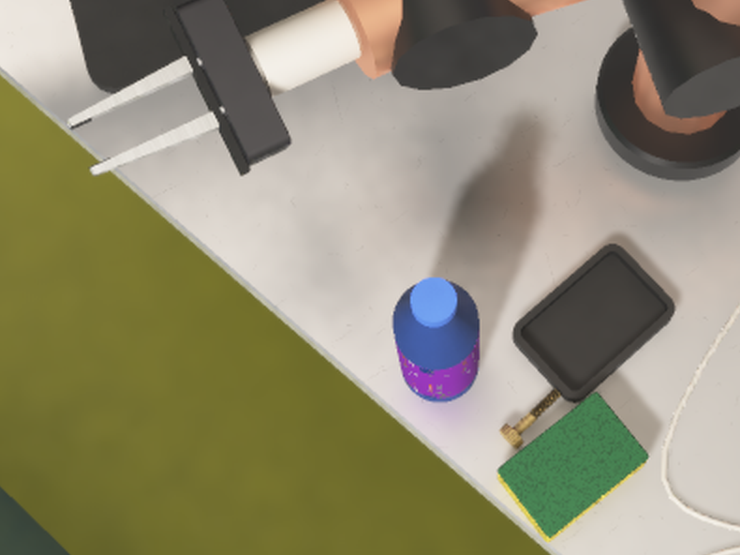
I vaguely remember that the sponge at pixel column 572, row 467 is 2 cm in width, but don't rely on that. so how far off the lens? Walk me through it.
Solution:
Actual size ≈ 6.1 cm
Edge pixels: (543, 431), (598, 500)
Apparent size = √((598 − 543)² + (500 − 431)²) = 88 px
Focal length ≈ 1550 px
Distance = focal length × actual size ÷ apparent size = 1550 × 6.1 ÷ 88 = 107.4 cm
